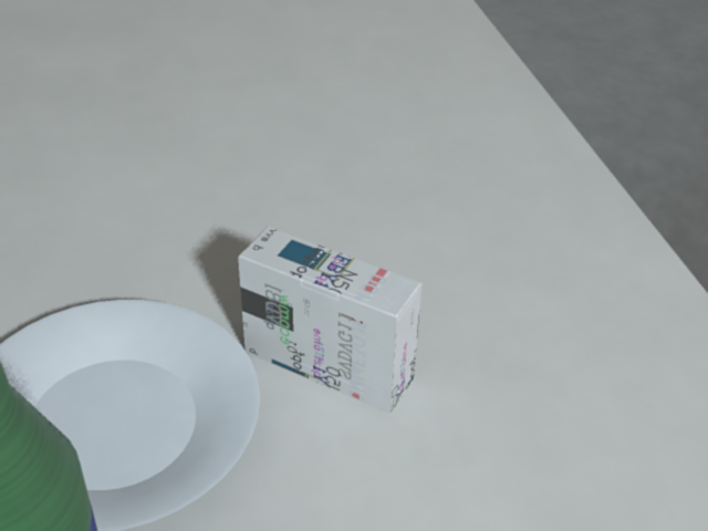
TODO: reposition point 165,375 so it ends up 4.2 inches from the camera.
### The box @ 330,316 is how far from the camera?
20.4 inches

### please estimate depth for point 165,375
21.7 inches

